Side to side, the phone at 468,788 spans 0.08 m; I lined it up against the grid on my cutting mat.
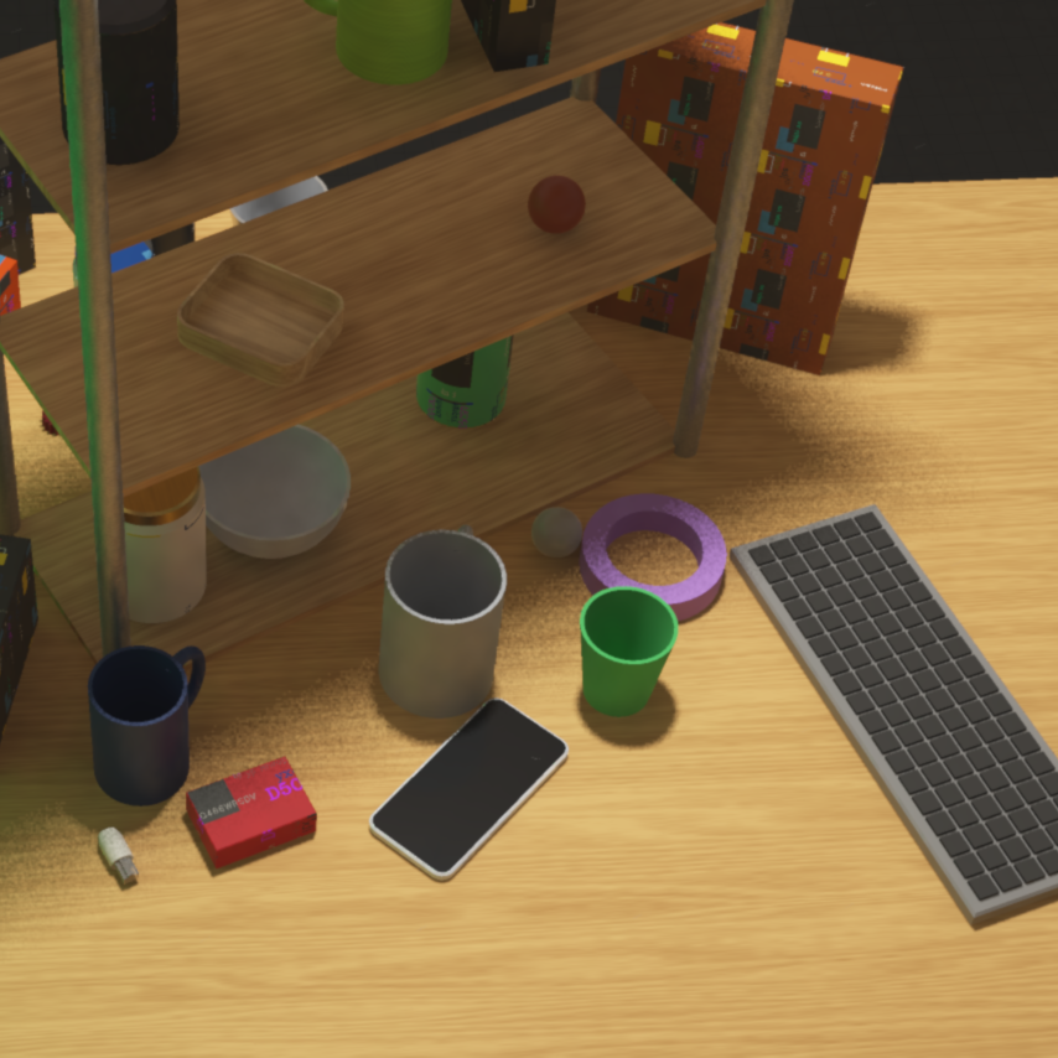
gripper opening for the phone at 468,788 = 0.08 m.
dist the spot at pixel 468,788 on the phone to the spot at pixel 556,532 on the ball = 0.26 m.
